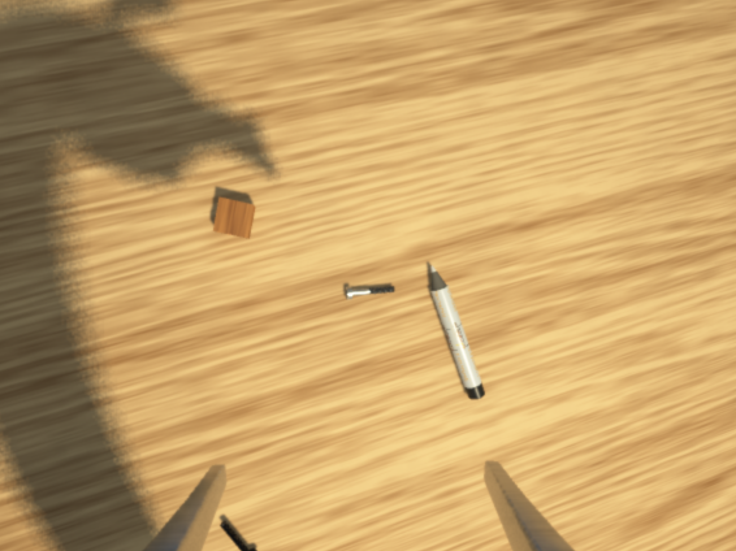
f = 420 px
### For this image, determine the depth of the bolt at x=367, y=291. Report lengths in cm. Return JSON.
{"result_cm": 37.2}

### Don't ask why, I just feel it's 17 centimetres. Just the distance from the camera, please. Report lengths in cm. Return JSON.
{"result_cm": 37.2}

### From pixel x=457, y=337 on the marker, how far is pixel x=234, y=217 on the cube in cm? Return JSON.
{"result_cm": 21.9}

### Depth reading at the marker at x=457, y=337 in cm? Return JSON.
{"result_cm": 38.6}

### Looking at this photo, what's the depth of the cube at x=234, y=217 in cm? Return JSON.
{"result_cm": 32.6}

